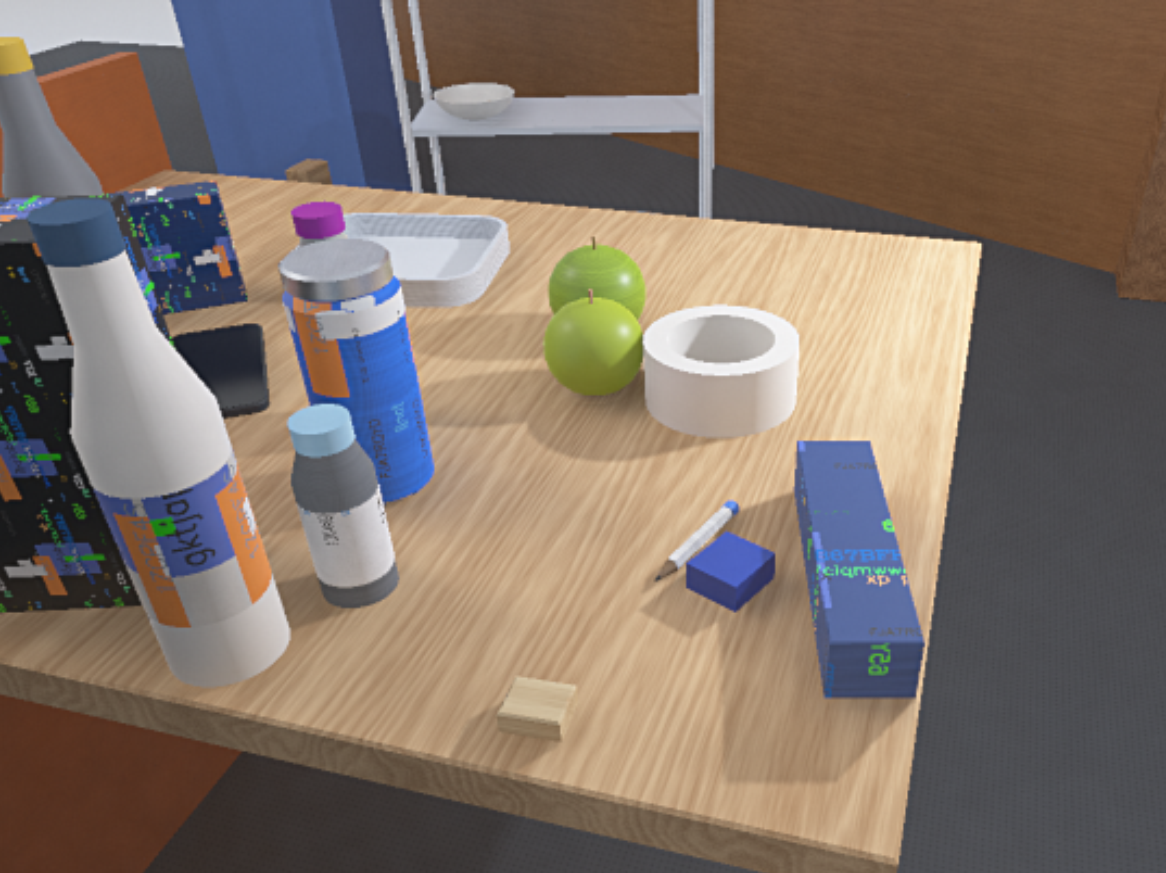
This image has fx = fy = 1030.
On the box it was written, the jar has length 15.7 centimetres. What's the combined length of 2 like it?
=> 31.4 centimetres
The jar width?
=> approximately 6.2 centimetres
